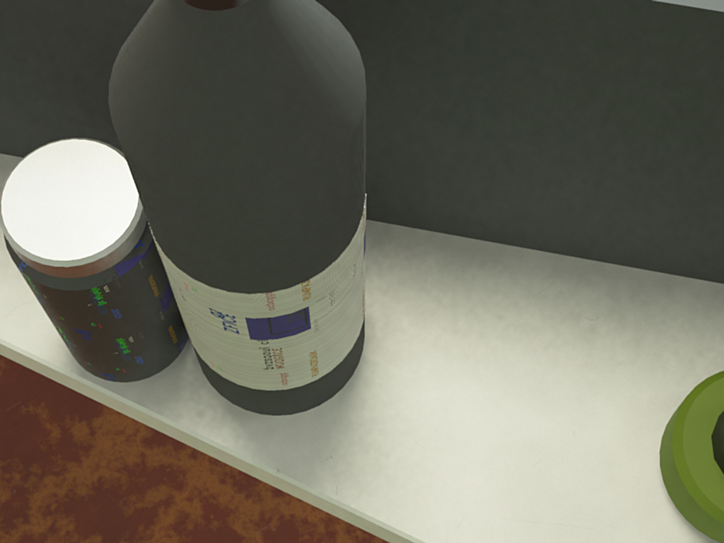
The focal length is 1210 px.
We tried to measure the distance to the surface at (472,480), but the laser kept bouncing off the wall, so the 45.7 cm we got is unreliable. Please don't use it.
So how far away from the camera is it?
59.3 cm from the camera.

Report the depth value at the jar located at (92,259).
About 48.6 cm from the camera.

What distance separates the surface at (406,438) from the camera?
Maybe 60.2 cm.

